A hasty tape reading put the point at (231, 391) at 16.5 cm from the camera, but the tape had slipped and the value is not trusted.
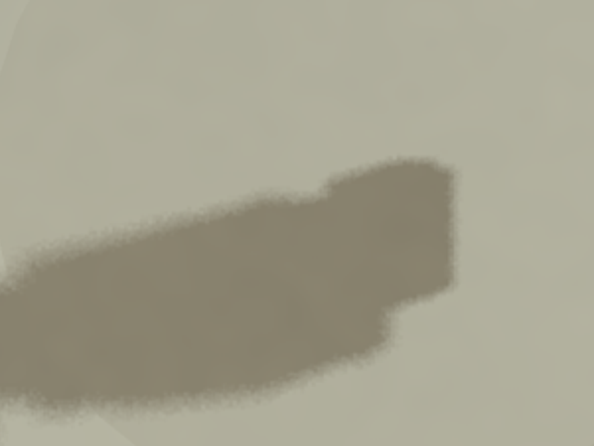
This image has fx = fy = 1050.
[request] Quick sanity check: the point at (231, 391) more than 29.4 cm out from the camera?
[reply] no
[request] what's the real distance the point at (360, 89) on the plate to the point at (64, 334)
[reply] 7.6 cm
